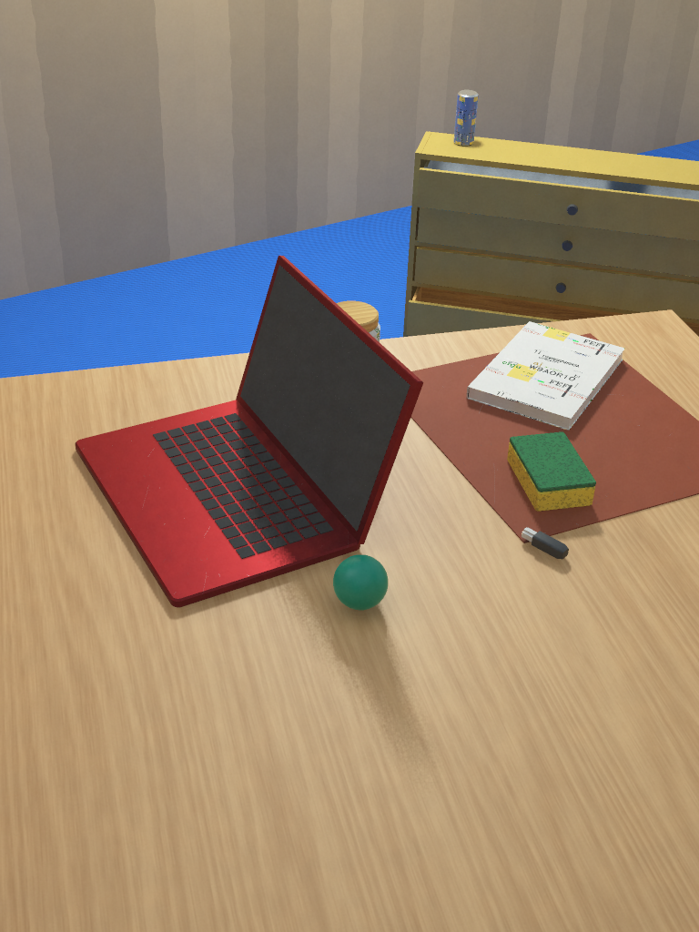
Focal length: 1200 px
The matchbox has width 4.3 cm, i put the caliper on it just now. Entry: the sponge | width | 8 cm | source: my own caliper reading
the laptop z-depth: 147 cm.
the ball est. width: 6 cm.
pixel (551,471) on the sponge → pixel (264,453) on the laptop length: 35 cm.
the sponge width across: 8 cm.
